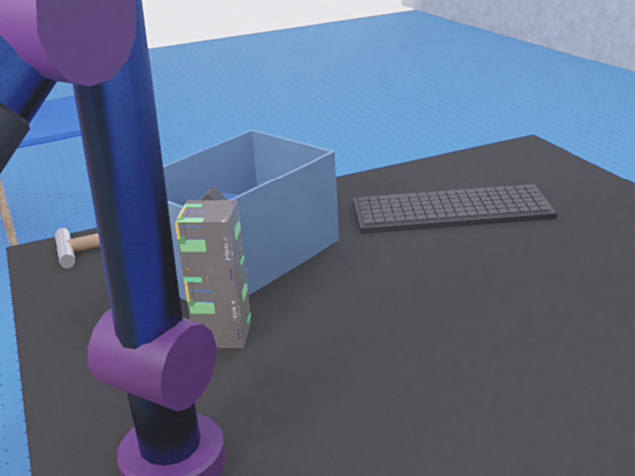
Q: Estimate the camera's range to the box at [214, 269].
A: 1043 mm
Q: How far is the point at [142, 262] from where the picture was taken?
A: 741 mm
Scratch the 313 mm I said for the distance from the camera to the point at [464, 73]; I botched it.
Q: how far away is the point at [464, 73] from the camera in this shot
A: 4583 mm
